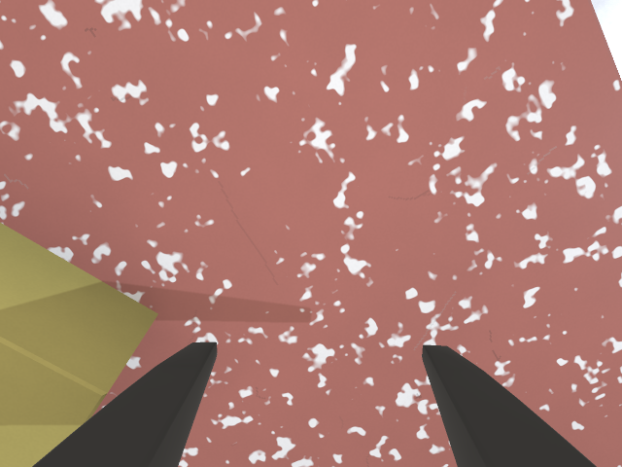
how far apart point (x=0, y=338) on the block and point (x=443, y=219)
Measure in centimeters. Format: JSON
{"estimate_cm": 12.8}
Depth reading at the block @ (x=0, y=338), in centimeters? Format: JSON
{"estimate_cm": 11.1}
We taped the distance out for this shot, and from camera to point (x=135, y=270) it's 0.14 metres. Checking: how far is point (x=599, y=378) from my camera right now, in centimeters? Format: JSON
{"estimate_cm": 15.5}
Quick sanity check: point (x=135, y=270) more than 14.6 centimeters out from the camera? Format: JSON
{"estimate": false}
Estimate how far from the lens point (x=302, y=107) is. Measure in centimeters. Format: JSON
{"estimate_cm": 12.7}
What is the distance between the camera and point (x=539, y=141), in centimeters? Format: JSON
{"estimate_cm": 13.1}
